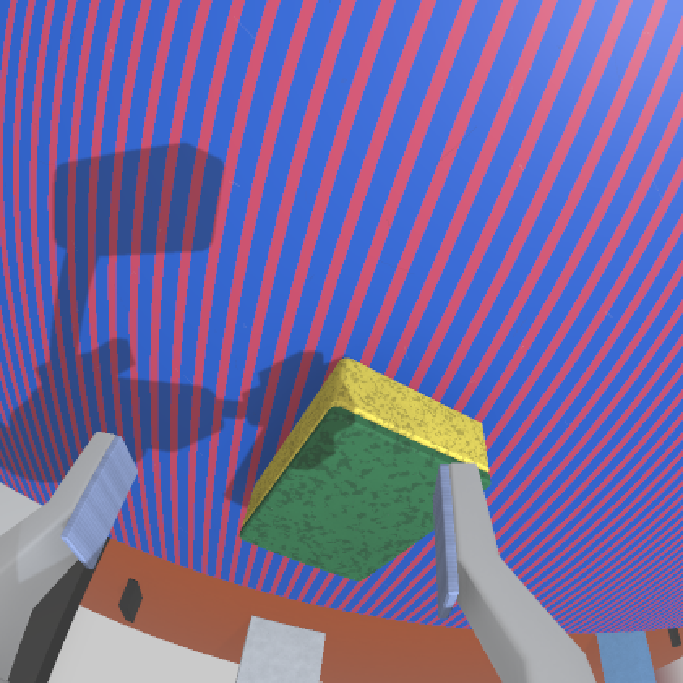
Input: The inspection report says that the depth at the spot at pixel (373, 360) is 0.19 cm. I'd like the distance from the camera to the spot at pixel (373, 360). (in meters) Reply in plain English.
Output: Roughly 0.186 metres. The 0.19 cm figure must have the wrong number or unit.
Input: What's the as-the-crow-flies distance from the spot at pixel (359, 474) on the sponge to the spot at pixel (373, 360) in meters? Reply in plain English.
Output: That's roughly 0.046 metres.
